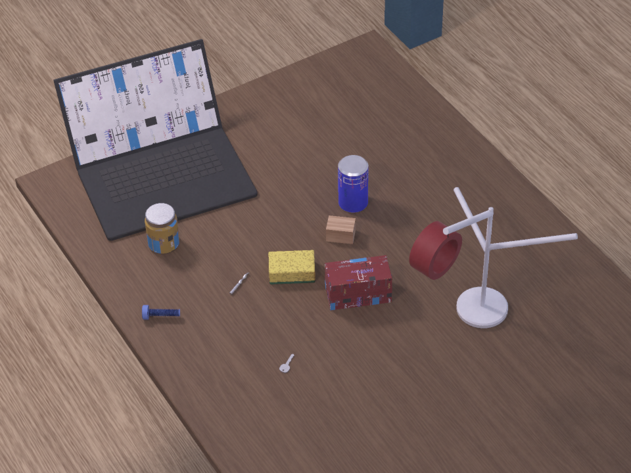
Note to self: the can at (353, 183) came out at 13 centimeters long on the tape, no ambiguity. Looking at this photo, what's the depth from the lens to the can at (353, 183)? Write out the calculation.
Actual size = 13.0 cm, as given
Edge pixels: (352, 155), (352, 212)
Size in pixels = 212 - 155 = 57 px
Focal length ~ 1590 px
Depth = focal length * actual size / size in pixels = 1590 * 13.0 / 57 = 362.6 cm
